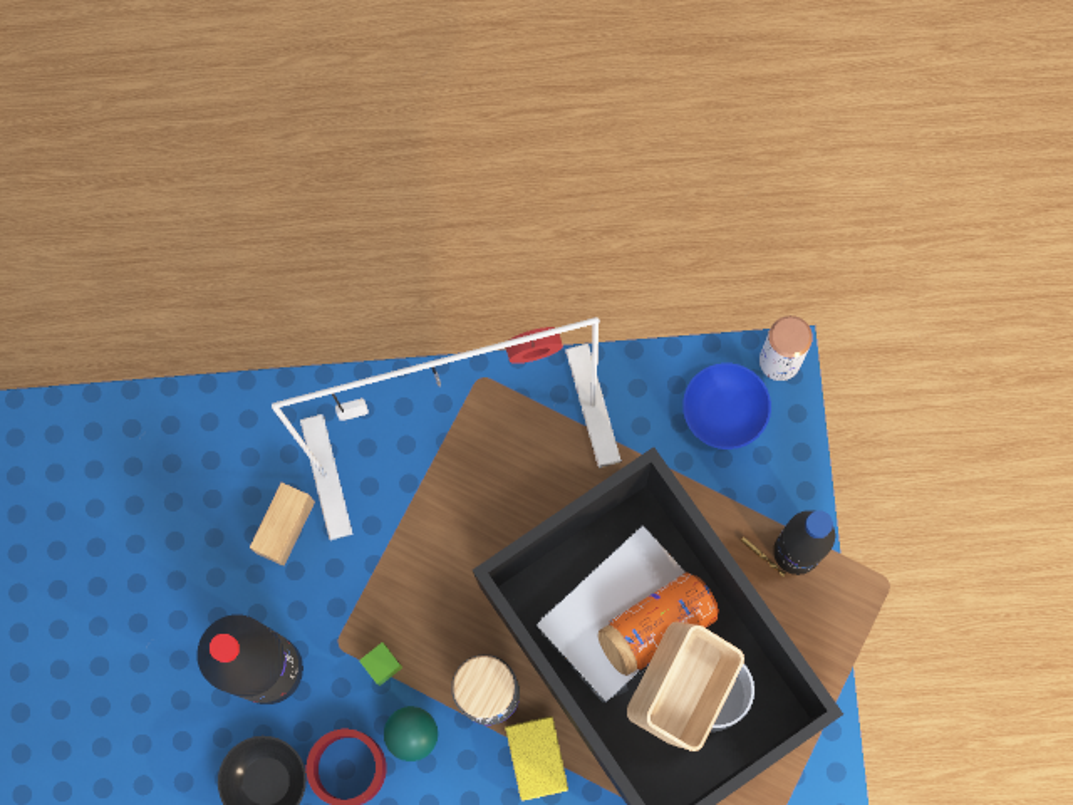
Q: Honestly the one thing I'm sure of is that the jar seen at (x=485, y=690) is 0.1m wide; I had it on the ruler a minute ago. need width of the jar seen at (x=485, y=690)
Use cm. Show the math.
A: Actual size ≈ 10.0 cm (as stated)
So the width is 10.0 cm.
